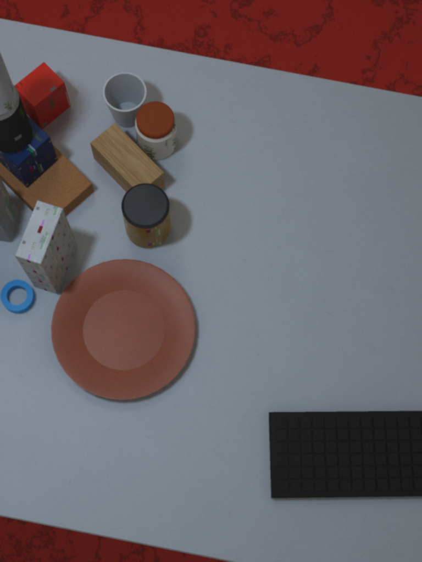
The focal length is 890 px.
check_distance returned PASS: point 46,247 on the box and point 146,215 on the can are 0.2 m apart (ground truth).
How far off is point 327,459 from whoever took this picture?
It's 1.61 m away.
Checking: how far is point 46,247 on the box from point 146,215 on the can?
0.2 m, as you mentioned.
